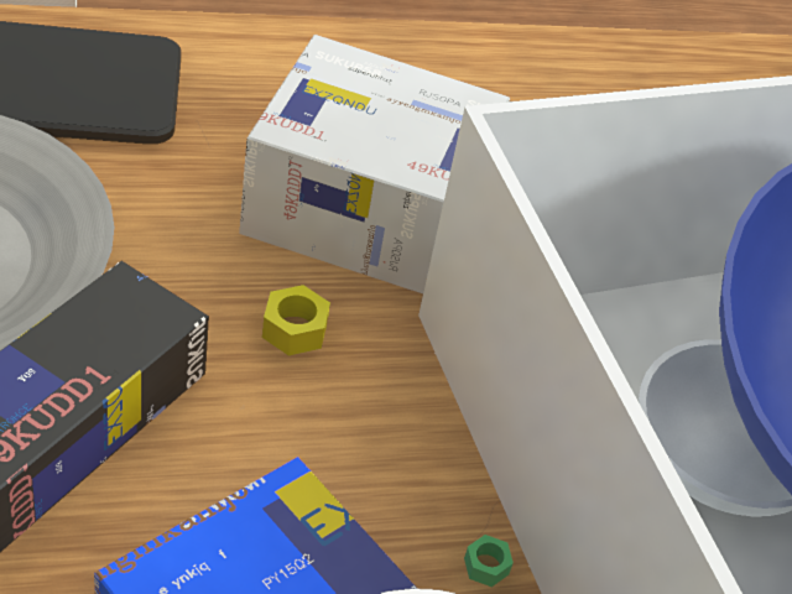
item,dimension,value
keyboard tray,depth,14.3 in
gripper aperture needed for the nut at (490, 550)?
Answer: I'd estimate 0.7 in.
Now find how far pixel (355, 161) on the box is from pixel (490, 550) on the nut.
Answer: About 6.9 in, straight-line.
